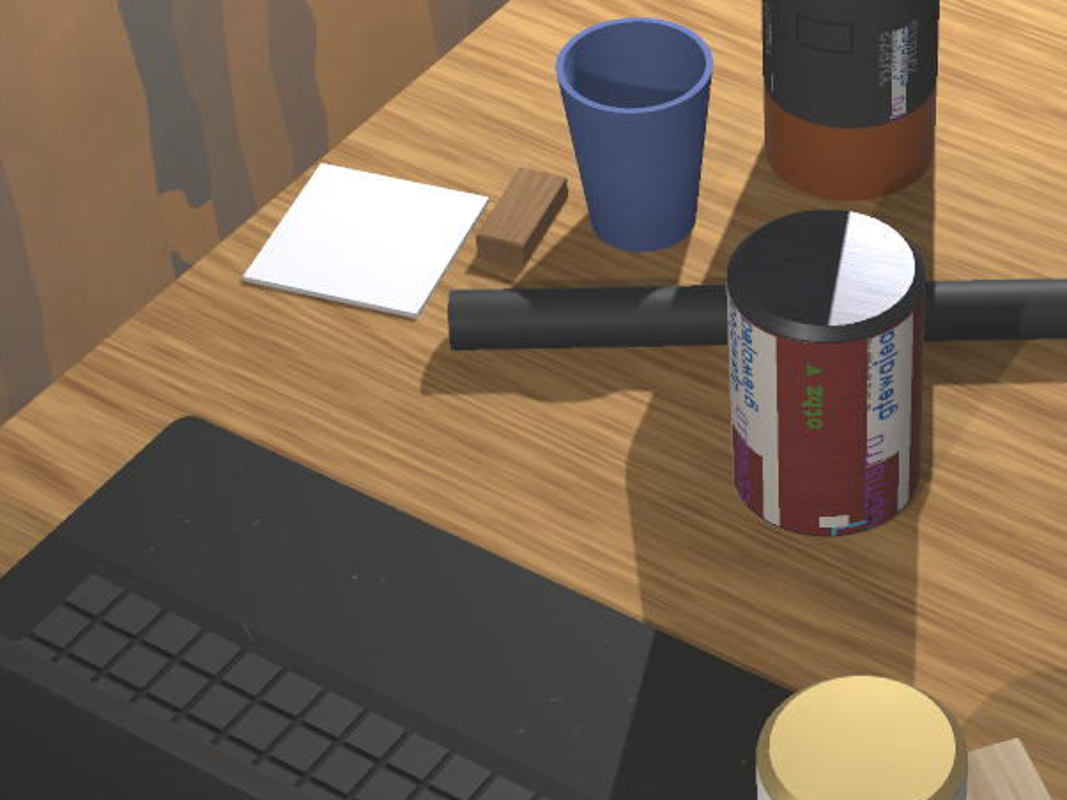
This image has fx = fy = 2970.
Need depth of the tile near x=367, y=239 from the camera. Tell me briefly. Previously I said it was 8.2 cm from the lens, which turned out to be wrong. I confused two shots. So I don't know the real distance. Estimated at 128.1 cm.
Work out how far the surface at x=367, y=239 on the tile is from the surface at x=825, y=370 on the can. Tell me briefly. Looks like 28.1 cm.
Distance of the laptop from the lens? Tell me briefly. 107.9 cm, roughly.
